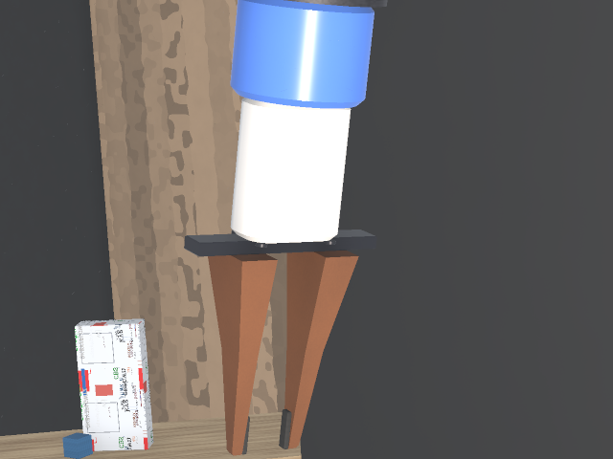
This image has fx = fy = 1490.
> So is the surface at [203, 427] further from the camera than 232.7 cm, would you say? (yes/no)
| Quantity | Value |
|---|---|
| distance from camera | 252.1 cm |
yes
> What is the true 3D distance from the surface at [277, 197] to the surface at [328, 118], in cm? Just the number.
4.5
